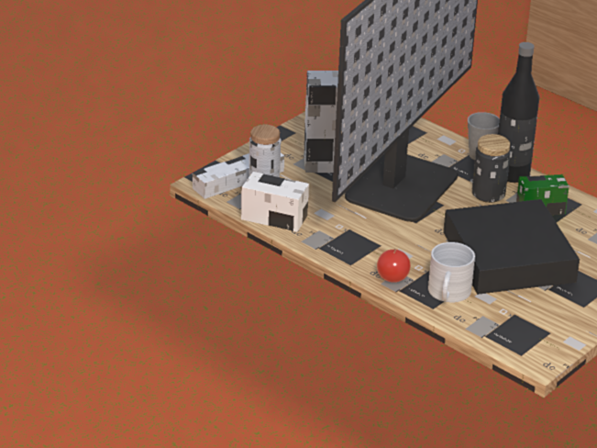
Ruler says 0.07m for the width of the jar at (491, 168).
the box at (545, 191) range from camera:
3.73m
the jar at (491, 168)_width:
0.07m
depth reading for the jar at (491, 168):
3.75m
